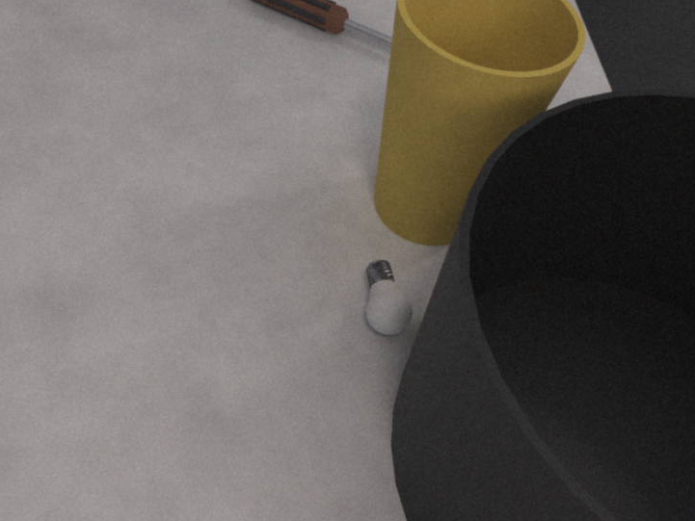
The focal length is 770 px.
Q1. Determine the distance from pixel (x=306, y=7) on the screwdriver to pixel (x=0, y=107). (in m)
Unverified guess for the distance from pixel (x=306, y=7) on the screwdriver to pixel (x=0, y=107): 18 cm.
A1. Straight line: 0.183 metres.

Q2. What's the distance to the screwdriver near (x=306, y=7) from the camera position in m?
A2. The depth is 0.467 metres.

